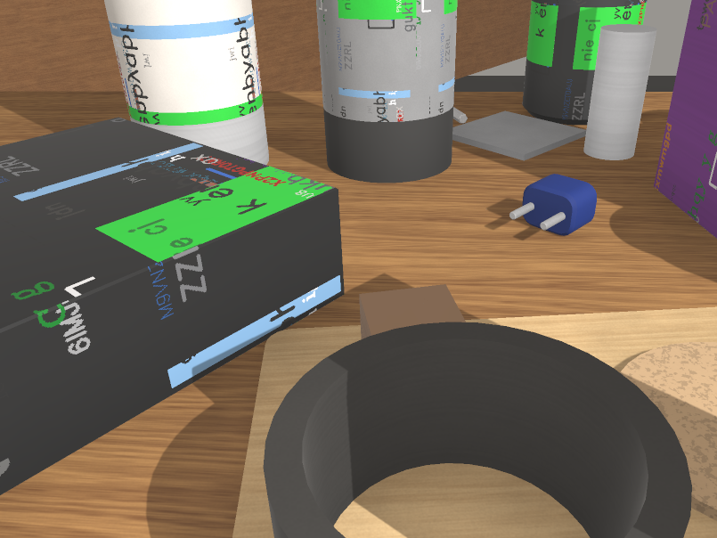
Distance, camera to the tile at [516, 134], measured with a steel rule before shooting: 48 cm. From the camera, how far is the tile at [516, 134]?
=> 48 cm
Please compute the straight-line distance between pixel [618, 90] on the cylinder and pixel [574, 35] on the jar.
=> roughly 8.4 cm
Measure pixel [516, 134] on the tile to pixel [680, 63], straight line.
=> roughly 14.1 cm
